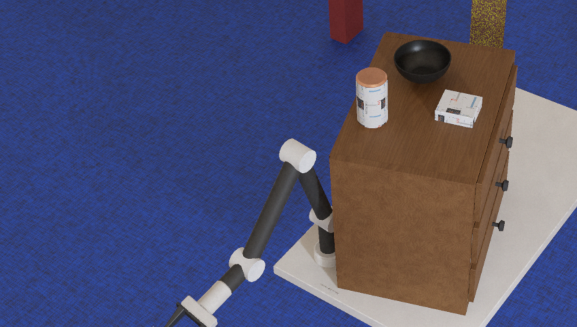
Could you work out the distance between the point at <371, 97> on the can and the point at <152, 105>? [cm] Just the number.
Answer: 208
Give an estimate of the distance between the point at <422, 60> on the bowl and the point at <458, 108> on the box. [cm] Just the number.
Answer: 20
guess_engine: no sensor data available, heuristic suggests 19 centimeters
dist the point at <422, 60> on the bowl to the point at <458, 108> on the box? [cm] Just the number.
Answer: 20
